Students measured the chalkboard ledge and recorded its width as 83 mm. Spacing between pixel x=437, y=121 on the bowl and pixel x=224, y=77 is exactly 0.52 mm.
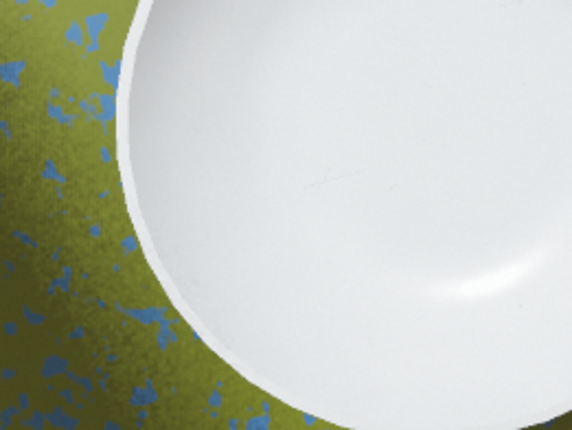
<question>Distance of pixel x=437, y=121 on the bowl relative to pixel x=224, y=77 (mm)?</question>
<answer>About 57 mm, going by the photo. Is 0.52 mm a typo?</answer>
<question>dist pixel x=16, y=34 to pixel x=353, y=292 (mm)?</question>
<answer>about 114 mm</answer>
